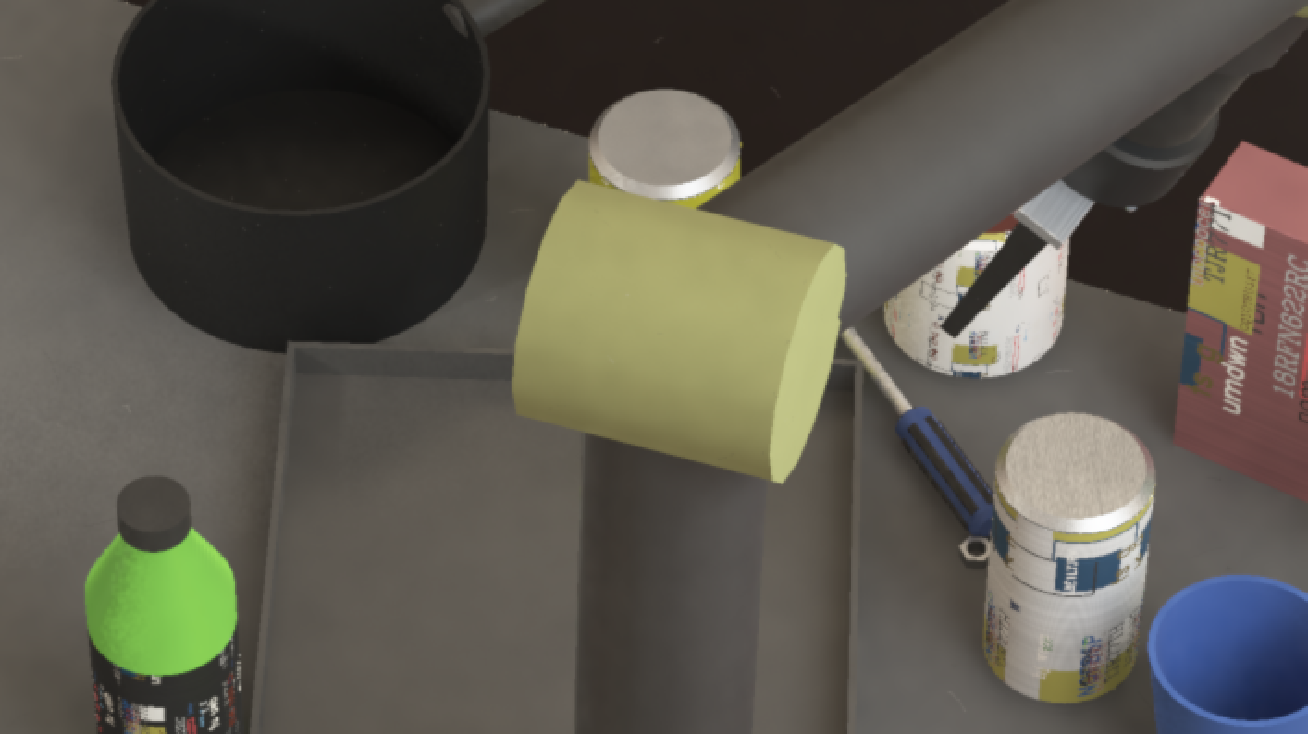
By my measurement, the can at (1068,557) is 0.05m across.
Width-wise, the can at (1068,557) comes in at 0.05m.
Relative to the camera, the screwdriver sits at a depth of 2.2m.
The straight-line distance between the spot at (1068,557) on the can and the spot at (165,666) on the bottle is 0.29m.
